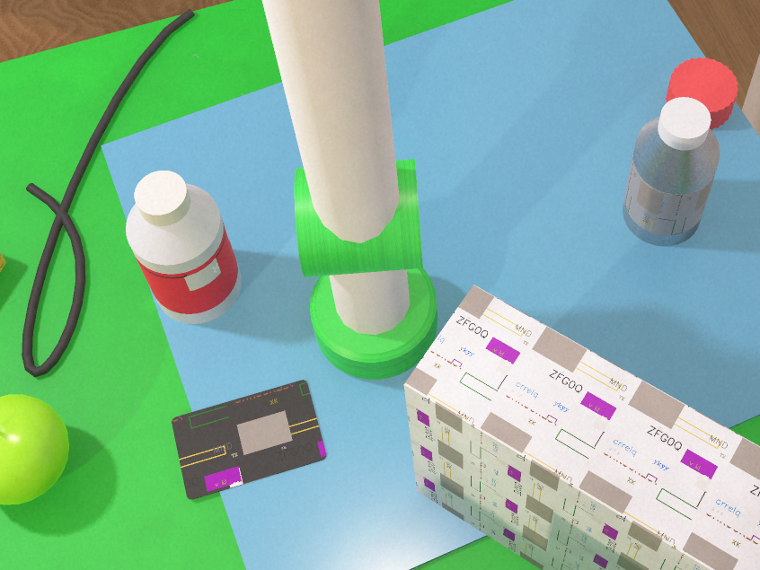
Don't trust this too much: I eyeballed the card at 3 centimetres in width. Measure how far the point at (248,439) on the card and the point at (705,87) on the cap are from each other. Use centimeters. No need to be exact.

39 centimetres.

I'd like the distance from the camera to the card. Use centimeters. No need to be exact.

77 centimetres.

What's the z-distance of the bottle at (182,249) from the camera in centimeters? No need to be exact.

74 centimetres.

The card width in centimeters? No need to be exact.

5 centimetres.

